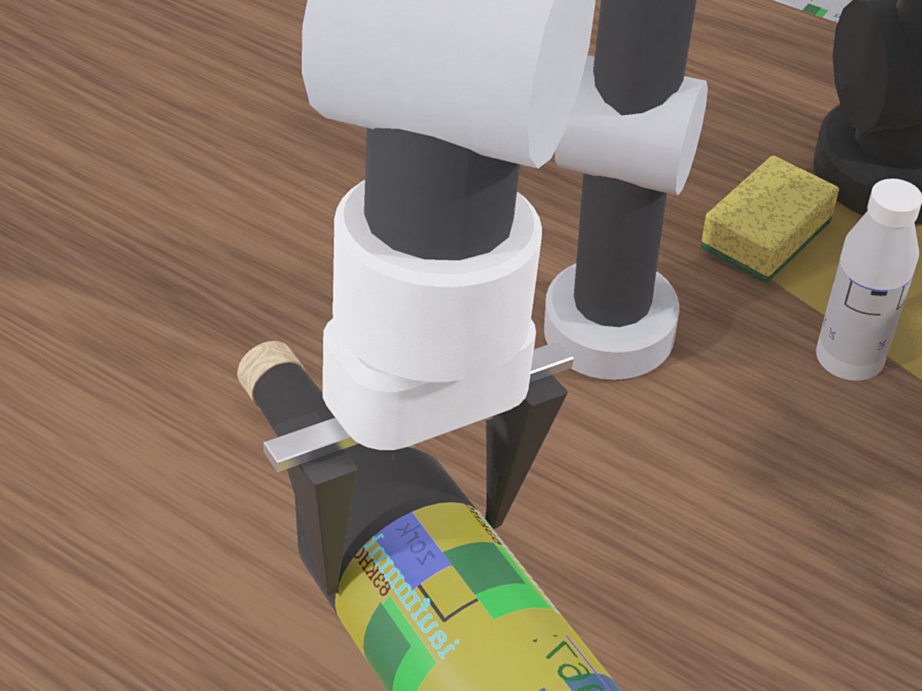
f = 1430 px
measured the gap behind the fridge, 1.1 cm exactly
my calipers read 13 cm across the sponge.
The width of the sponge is 13 cm.
